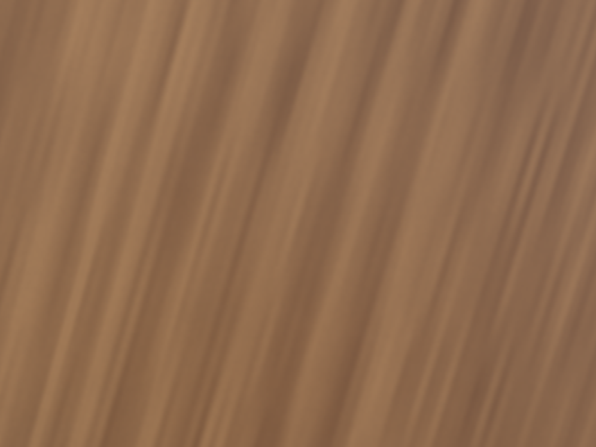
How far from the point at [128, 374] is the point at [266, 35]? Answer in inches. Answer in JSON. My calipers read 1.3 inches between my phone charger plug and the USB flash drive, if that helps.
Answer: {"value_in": 2}
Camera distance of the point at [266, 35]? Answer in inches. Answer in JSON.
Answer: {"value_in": 6.6}
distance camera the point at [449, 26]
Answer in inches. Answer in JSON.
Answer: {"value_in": 6.7}
